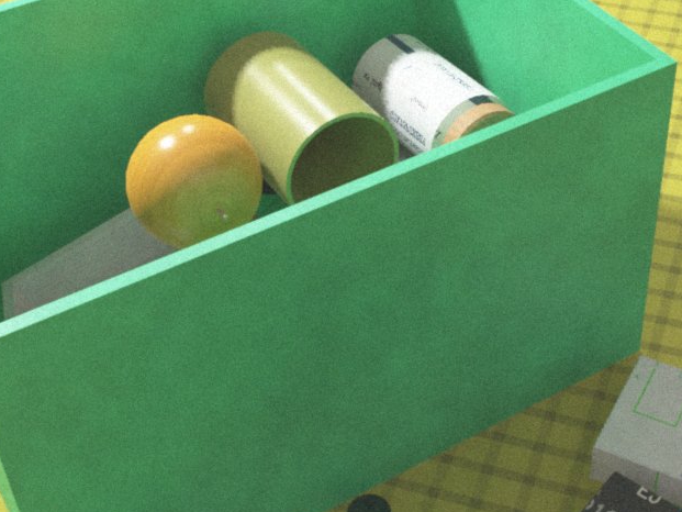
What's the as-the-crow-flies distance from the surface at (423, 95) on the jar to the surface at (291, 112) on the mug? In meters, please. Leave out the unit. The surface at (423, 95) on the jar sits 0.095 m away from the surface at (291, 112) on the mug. 0.095
